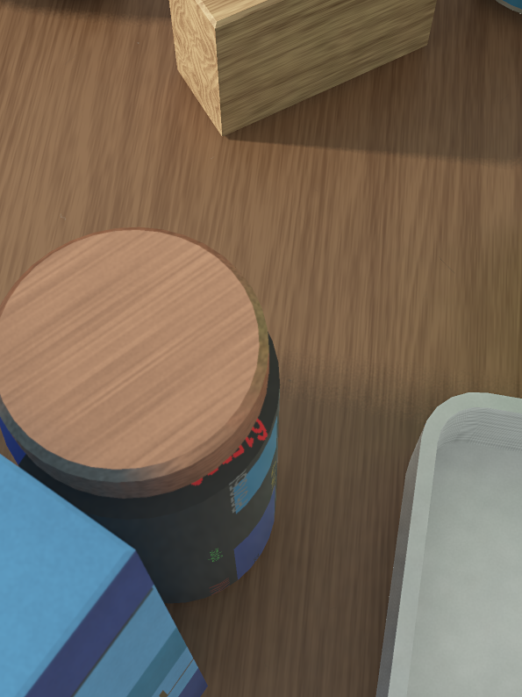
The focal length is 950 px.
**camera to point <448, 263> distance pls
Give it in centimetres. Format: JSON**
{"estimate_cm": 34.5}

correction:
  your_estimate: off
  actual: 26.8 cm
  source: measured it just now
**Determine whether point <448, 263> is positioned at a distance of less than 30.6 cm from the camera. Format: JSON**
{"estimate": true}

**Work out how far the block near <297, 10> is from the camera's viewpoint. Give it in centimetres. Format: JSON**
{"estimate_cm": 25.7}

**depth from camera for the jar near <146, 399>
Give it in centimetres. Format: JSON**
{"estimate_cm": 14.8}

